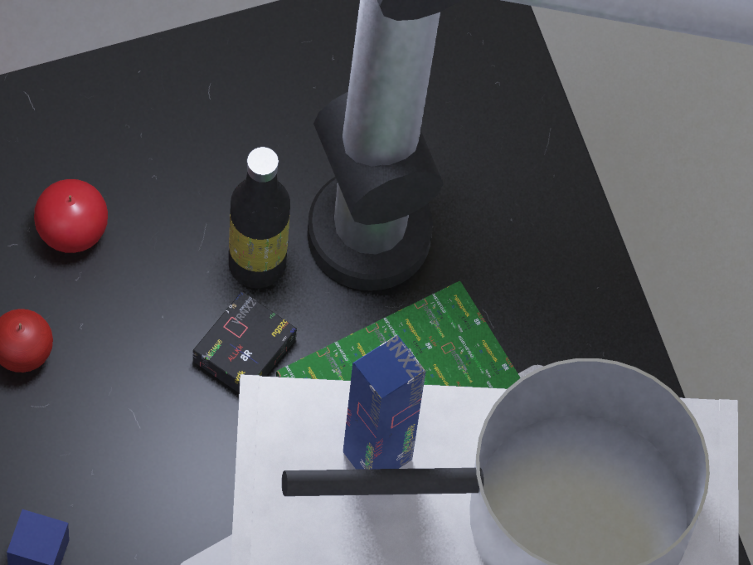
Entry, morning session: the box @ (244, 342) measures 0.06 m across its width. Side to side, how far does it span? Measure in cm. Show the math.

True size = 6.0 cm (your figure)
No estimate is needed, so the answer is 6.0 cm.
